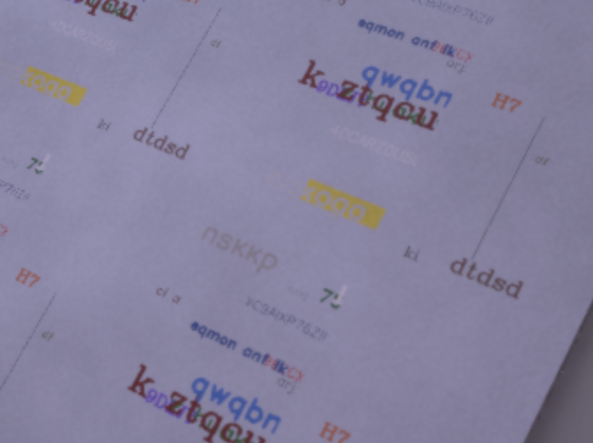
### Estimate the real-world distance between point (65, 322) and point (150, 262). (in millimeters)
about 20 millimetres

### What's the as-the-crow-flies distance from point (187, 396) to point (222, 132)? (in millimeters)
about 53 millimetres

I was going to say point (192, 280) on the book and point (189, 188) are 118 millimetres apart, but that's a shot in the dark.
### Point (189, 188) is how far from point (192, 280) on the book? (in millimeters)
about 19 millimetres

